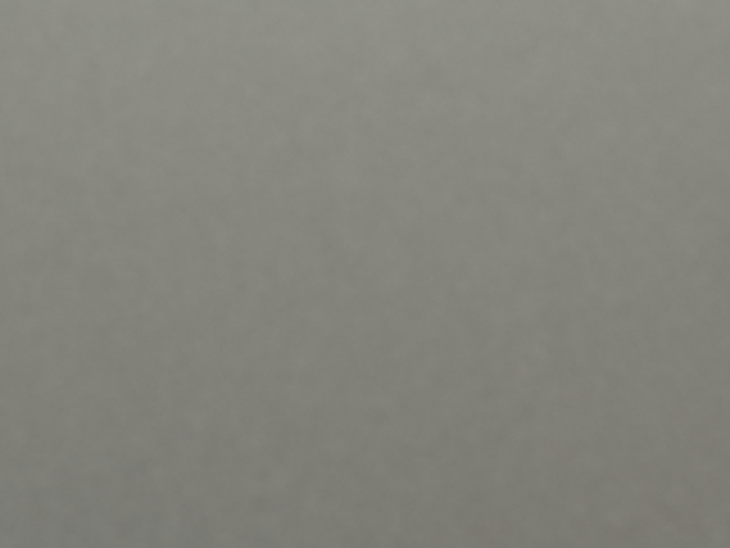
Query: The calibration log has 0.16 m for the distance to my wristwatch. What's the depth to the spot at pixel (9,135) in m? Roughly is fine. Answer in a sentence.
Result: The depth of the spot at pixel (9,135) is 0.56 m.
